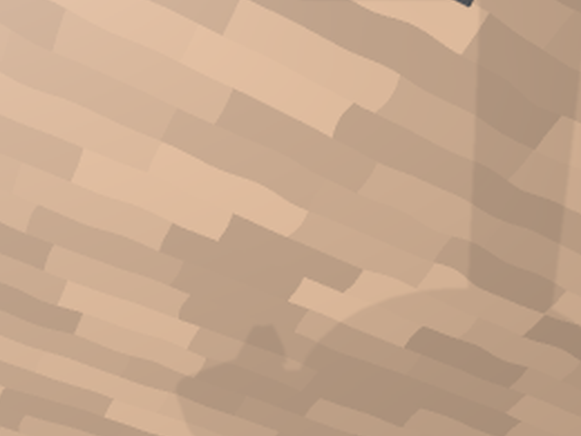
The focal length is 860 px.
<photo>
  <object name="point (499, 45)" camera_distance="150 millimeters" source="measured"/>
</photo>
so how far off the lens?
150 millimeters

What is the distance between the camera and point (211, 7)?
roughly 154 millimeters

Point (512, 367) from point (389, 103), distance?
roughly 81 millimeters

